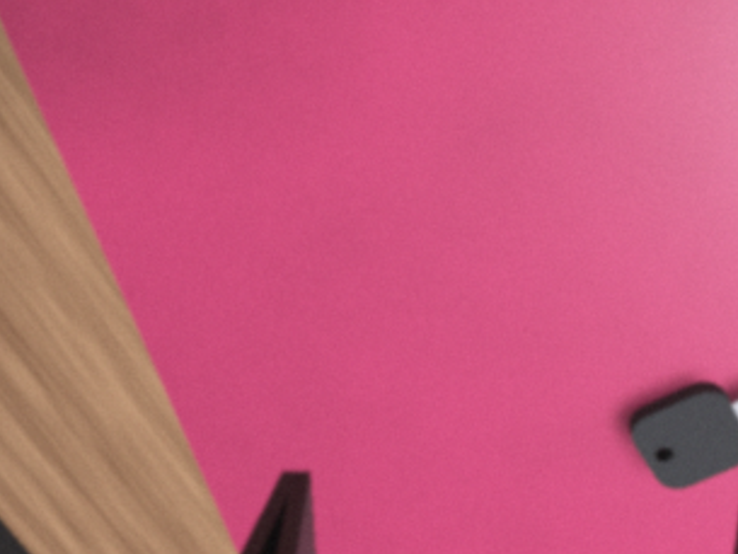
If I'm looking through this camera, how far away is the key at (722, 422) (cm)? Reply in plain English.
The key at (722, 422) sits 21.9 cm from the camera.

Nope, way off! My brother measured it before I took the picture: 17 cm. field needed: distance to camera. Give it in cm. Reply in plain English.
The distance from the camera to the key at (722, 422) is 17 cm.

